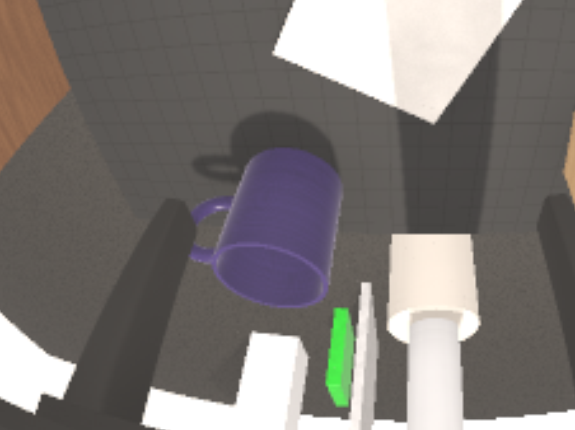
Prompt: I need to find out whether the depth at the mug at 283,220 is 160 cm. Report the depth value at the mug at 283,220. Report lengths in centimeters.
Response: 25 cm.

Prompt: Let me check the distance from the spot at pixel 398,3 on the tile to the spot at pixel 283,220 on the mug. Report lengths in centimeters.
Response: 13.2 cm.

